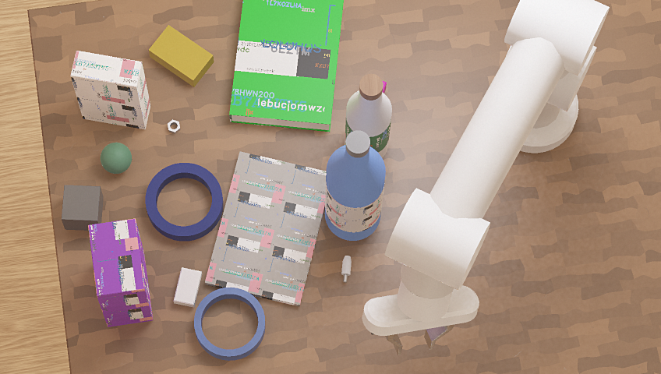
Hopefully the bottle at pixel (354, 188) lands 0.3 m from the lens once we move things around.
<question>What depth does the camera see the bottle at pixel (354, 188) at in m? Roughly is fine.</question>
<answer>2.7 m</answer>
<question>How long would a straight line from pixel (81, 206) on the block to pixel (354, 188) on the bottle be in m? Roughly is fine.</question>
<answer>0.4 m</answer>
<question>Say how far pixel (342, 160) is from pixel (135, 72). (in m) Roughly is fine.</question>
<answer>0.3 m</answer>
